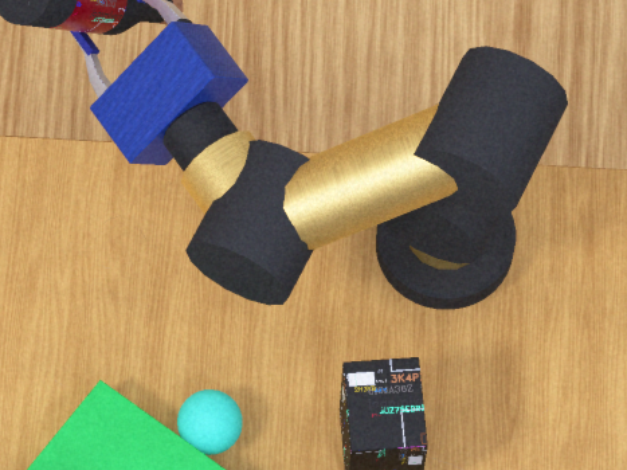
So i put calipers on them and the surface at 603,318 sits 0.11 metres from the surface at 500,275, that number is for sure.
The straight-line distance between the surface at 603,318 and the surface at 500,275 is 0.11 metres.
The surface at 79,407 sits 2.71 metres from the camera.
